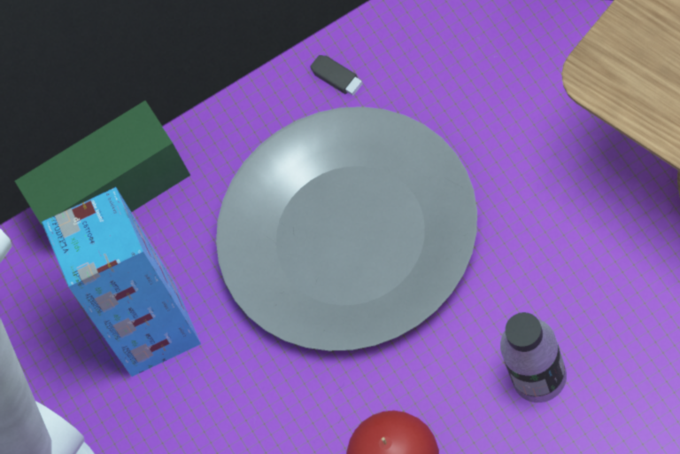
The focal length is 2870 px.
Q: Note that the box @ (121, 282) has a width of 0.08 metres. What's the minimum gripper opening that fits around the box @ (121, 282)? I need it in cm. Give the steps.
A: Physical size = 8.0 cm (given)
So the width is 8.0 cm.
